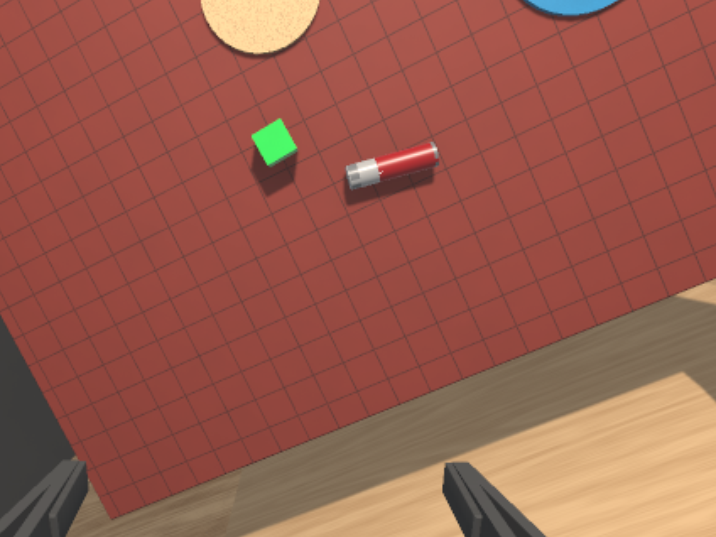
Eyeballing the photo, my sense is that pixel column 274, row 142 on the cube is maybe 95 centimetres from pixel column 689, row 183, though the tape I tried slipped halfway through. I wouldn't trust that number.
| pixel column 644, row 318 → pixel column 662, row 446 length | 28 centimetres |
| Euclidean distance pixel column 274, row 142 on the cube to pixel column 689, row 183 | 30 centimetres |
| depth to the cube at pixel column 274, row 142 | 33 centimetres |
